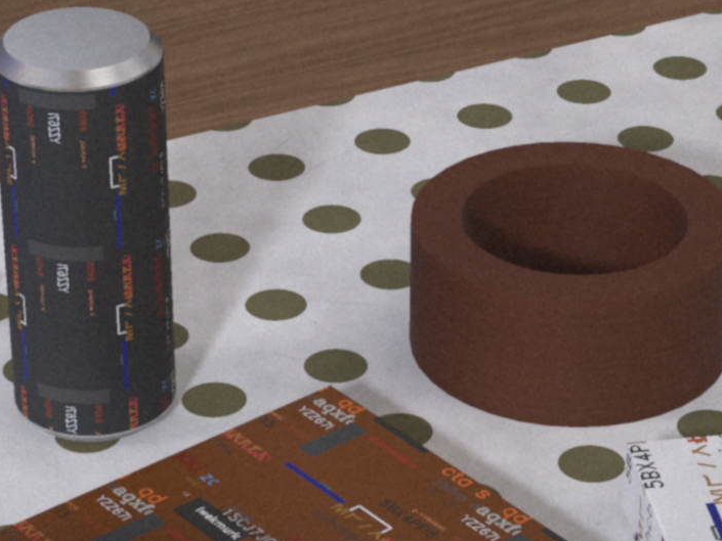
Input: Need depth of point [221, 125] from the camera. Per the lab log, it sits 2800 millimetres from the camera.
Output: 2800 millimetres.
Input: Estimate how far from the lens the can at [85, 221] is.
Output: Approximately 919 millimetres.
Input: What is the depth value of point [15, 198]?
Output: Approximately 924 millimetres.
